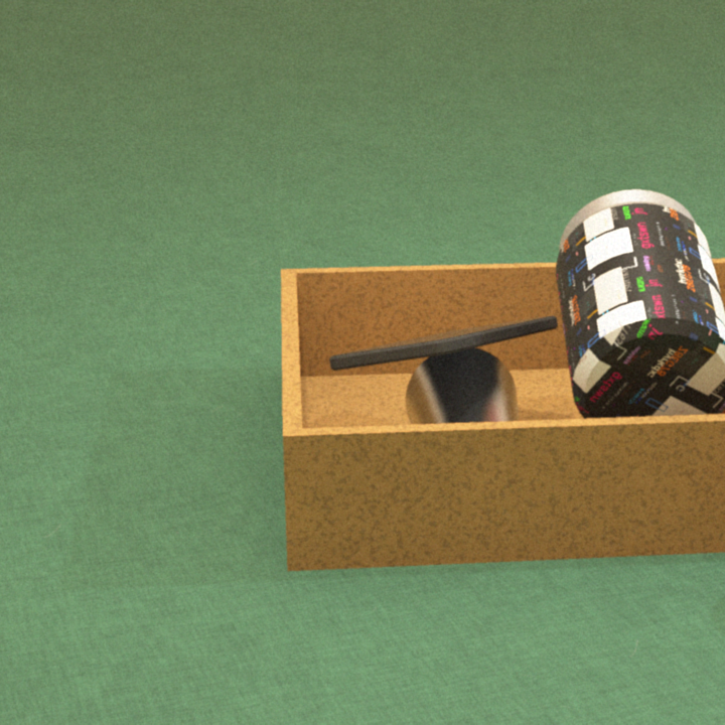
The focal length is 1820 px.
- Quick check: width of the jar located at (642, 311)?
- 8.6 cm wide.
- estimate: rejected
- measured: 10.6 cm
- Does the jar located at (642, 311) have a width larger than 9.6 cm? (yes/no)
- yes
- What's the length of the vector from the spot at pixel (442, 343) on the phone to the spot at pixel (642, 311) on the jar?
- 13.3 cm
